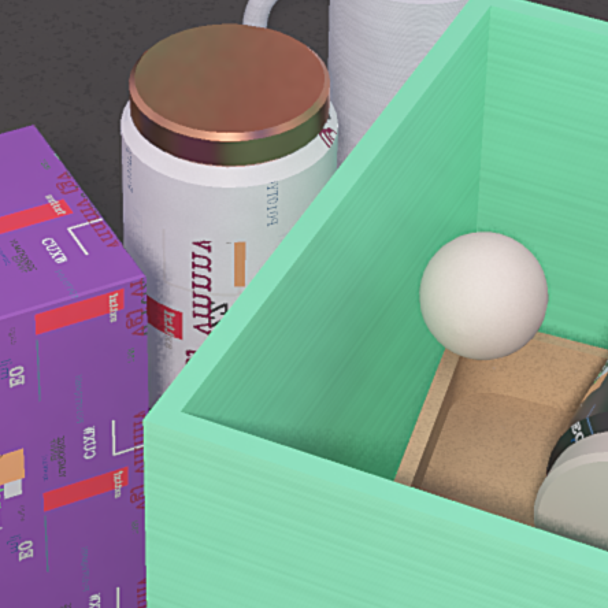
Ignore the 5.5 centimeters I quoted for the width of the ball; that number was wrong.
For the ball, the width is 4.2 centimeters.
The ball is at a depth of 101.6 centimeters.
